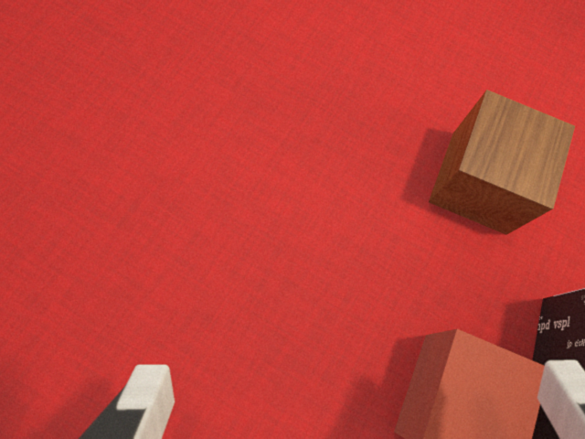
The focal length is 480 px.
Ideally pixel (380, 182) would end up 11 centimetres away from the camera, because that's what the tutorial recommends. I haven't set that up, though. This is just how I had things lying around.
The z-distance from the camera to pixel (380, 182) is 22 centimetres.
